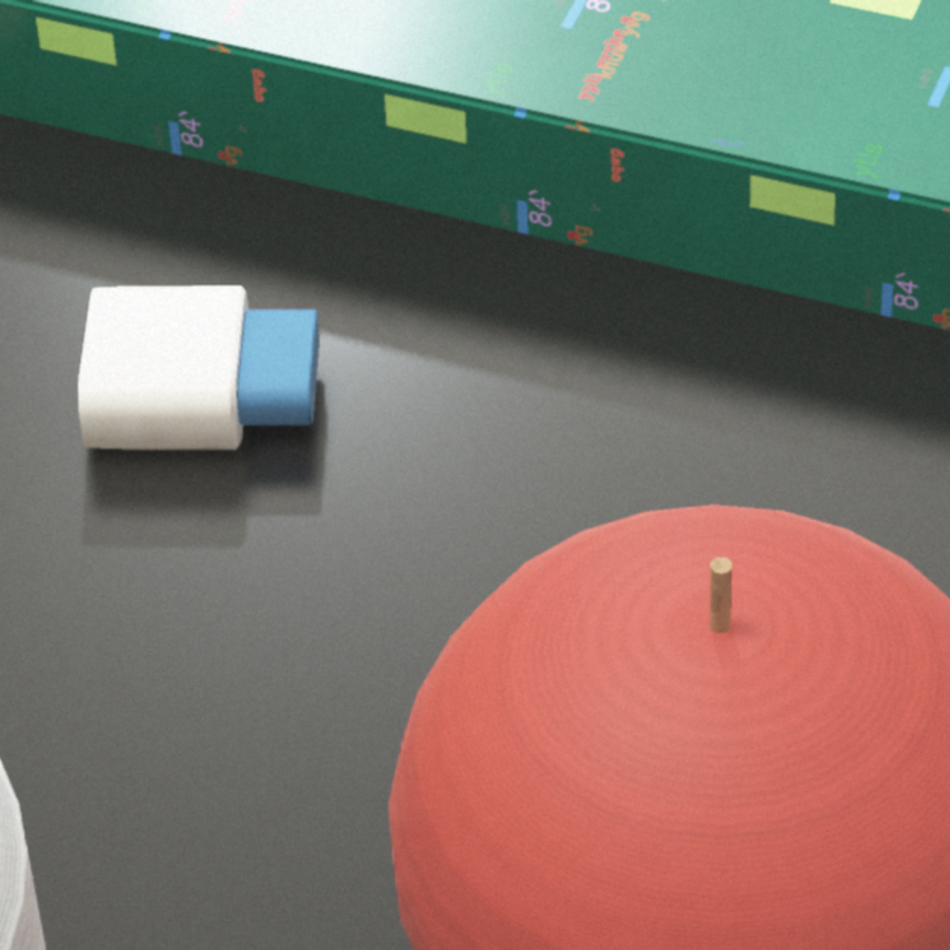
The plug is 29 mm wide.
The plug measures 29 mm across.
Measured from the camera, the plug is 485 mm away.
